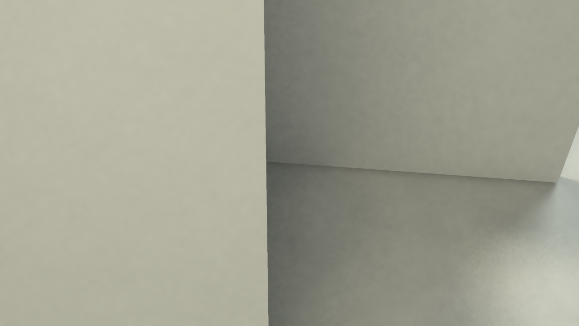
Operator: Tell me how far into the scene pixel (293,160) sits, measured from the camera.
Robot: 89.4 centimeters or so.
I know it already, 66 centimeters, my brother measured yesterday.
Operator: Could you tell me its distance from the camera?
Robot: 66 centimeters from the camera.
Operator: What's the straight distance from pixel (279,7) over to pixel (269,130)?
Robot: 11.7 centimeters
